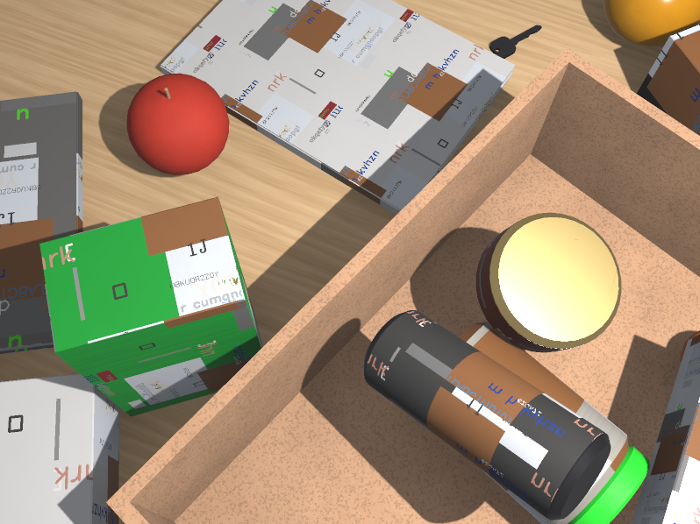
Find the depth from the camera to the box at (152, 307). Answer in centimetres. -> 40.7 centimetres.
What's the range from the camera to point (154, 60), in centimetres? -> 66.4 centimetres.
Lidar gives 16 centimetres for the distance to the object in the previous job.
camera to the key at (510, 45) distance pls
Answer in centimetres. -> 66.8 centimetres.
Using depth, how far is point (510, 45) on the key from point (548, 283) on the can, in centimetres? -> 27.6 centimetres.
